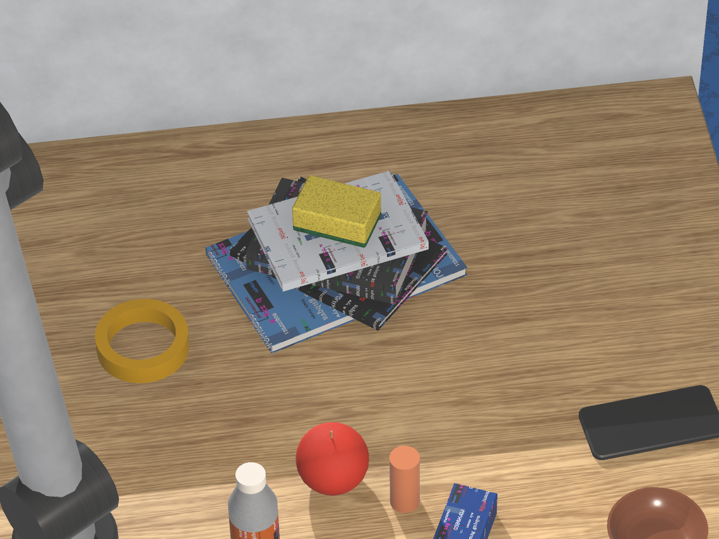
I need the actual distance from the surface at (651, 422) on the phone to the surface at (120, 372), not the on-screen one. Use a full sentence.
The distance from the surface at (651, 422) on the phone to the surface at (120, 372) is 0.58 m.

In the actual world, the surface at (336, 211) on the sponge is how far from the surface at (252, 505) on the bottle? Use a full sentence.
Going straight from the surface at (336, 211) on the sponge to the surface at (252, 505) on the bottle covers 0.44 m.

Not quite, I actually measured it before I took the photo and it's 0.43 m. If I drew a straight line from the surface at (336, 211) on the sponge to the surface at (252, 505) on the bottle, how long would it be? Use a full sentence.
The distance from the surface at (336, 211) on the sponge to the surface at (252, 505) on the bottle is 0.43 m.

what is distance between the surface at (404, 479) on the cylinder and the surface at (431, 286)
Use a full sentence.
Between the surface at (404, 479) on the cylinder and the surface at (431, 286), the distance is 0.32 m.

